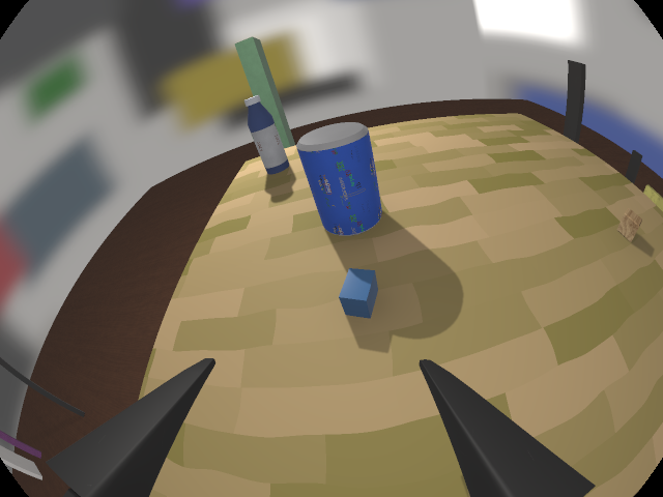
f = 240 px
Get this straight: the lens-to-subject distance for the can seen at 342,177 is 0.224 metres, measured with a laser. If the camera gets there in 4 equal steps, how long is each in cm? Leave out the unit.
5.6
